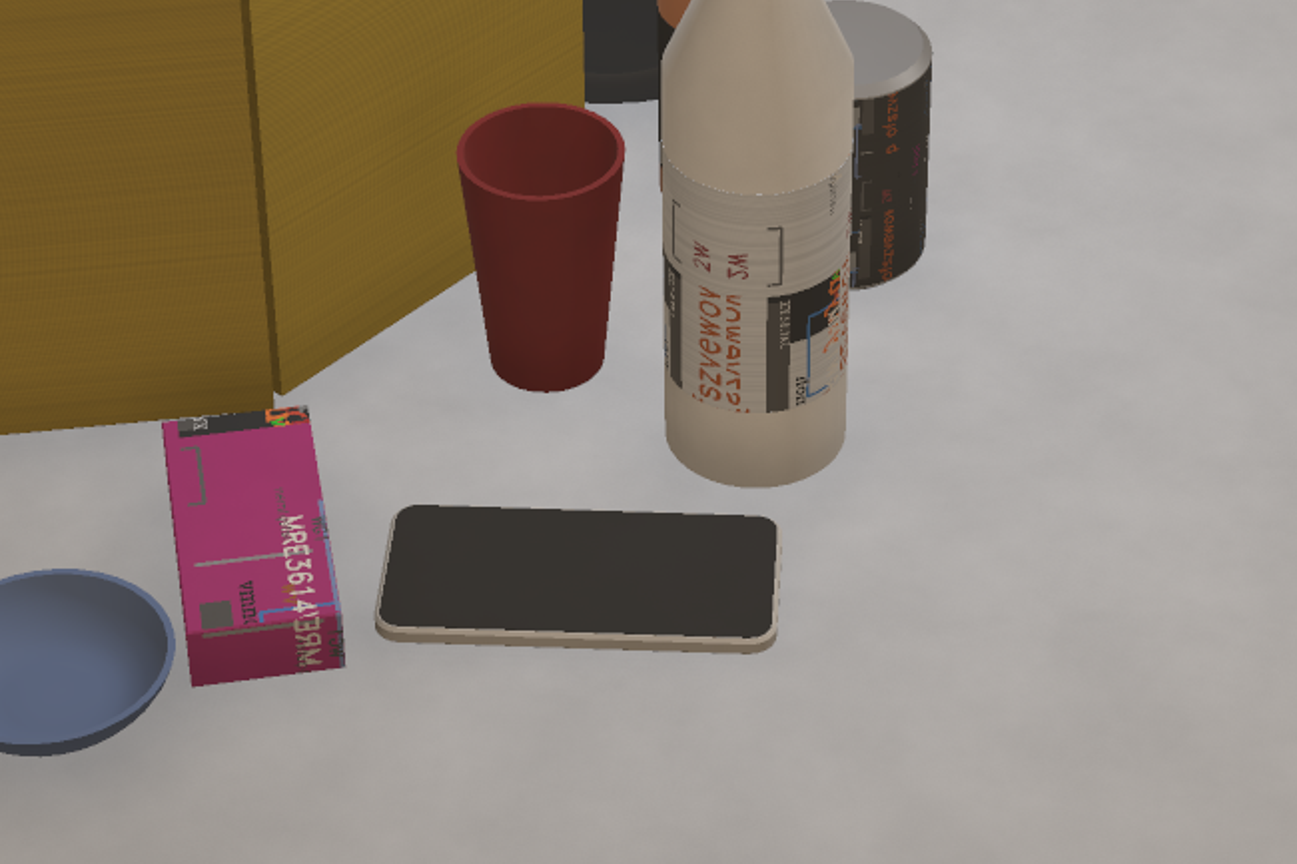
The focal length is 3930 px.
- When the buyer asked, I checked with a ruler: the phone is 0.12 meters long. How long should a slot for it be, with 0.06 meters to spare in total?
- 0.18 meters
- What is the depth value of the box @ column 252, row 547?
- 1.17 meters
